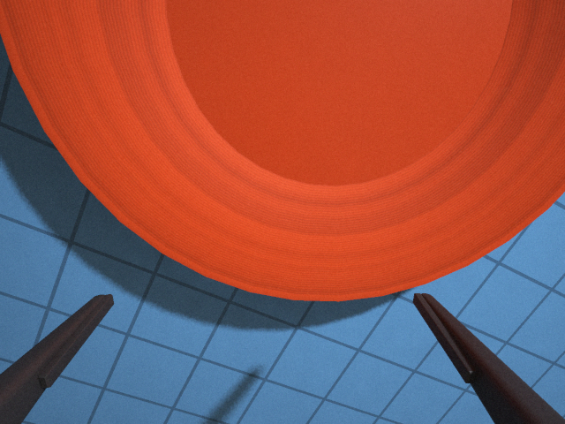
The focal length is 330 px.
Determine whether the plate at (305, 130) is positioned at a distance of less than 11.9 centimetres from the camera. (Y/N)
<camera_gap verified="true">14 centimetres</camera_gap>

N.

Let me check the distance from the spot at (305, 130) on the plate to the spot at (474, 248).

~9.2 centimetres.

